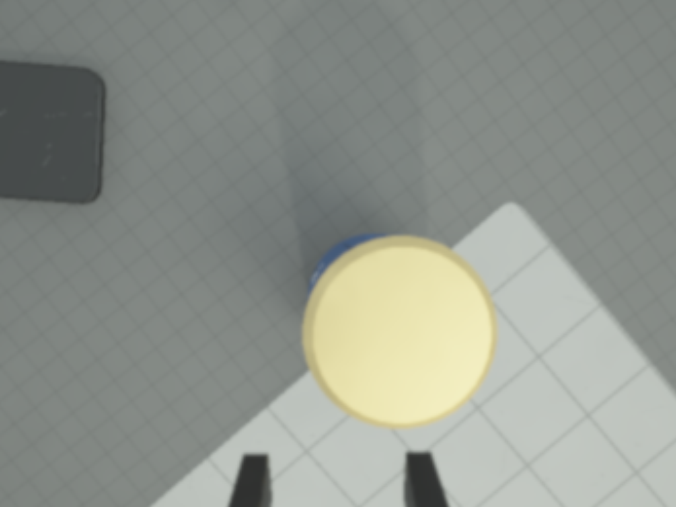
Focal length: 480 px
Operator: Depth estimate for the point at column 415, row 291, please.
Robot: 17.8 centimeters
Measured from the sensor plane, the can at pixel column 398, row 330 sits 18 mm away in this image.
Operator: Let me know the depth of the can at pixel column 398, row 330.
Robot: That 18 mm doesn't fit this picture. I'd estimate 17.8 centimeters.
